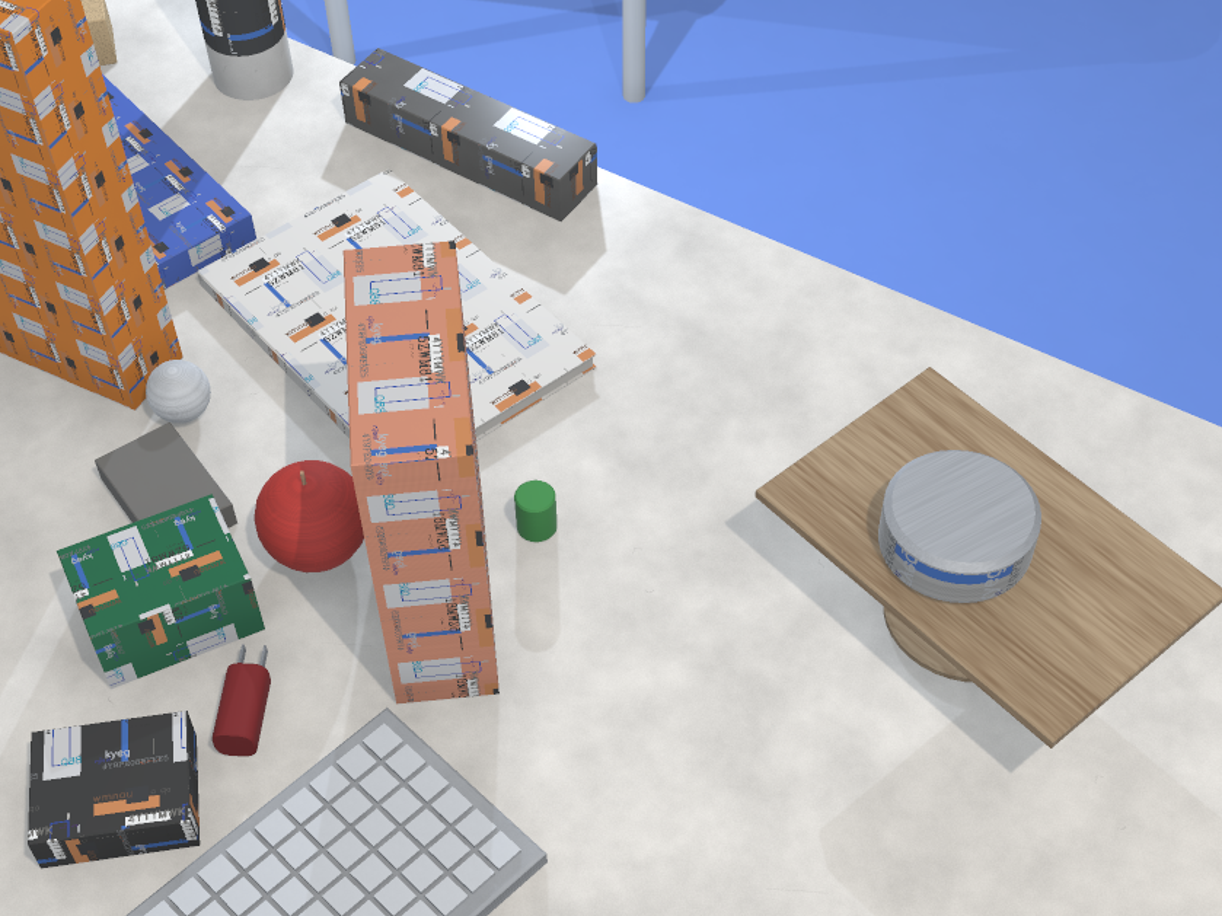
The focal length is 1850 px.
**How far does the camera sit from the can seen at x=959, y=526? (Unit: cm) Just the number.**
98.9

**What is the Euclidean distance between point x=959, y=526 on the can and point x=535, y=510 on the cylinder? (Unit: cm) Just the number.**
25.4

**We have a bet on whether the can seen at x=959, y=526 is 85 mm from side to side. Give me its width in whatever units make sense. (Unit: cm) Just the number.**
8.3

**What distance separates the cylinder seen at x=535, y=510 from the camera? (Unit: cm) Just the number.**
109.5

